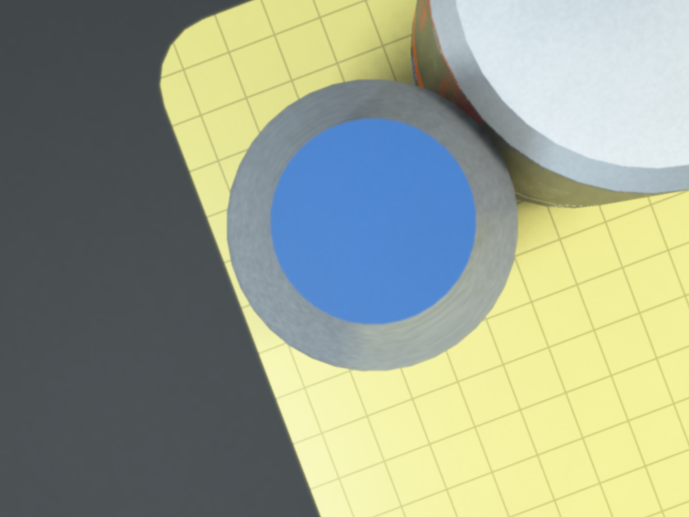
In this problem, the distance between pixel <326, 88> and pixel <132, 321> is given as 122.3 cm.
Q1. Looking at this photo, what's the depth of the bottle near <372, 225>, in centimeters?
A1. The depth is 29.6 cm.

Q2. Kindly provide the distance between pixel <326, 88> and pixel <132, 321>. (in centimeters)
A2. Based on your figure, 122.3 cm.

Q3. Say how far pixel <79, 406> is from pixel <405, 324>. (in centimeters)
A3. I get 126.4 cm.

